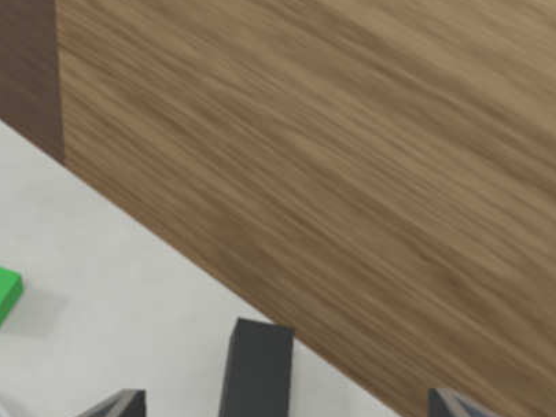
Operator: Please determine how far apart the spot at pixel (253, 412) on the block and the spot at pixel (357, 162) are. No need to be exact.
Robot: 0.4 m.
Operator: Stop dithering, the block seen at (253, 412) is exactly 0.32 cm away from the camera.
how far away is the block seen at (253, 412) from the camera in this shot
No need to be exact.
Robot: That 0.32 cm doesn't fit this picture. I'd estimate 0.32 m.
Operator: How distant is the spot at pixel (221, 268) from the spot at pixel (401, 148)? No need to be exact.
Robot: 0.45 m.
